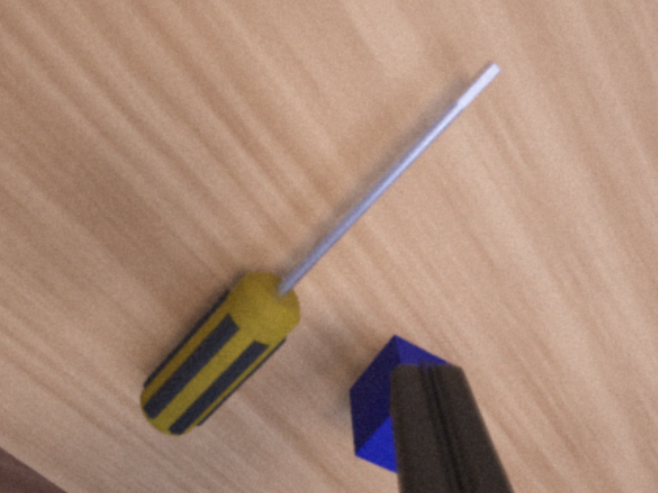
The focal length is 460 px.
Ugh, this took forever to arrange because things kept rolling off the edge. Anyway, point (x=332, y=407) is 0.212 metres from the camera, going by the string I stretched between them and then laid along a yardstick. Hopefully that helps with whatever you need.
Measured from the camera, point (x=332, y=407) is 0.212 metres away.
